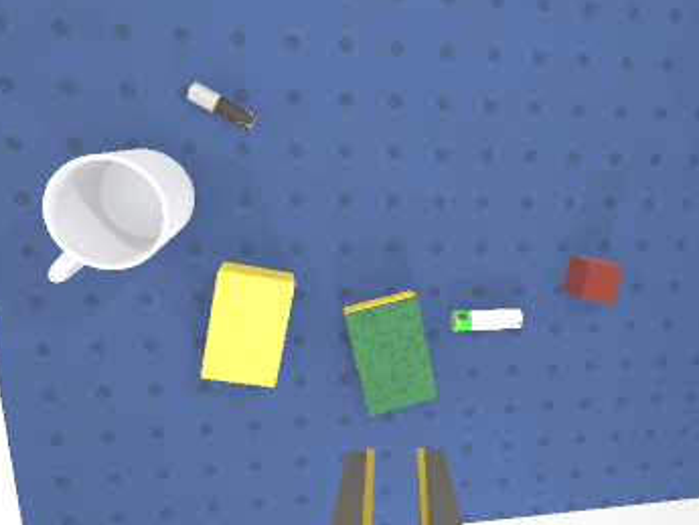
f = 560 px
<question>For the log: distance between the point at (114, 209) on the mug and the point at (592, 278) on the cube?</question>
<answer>~40.7 cm</answer>
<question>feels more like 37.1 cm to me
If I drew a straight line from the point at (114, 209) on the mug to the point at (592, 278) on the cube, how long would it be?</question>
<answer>~40.7 cm</answer>
